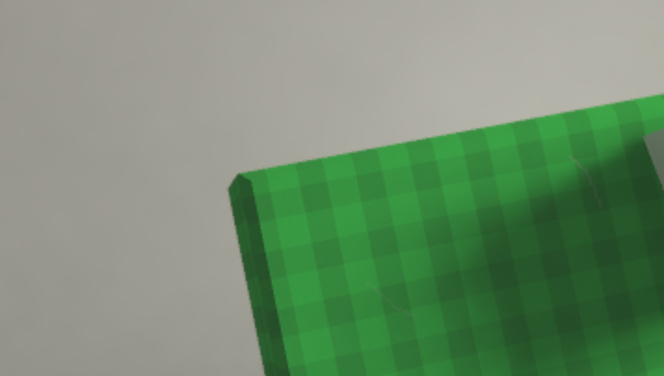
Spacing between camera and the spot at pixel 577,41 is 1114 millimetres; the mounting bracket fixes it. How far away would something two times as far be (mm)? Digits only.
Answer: 2228
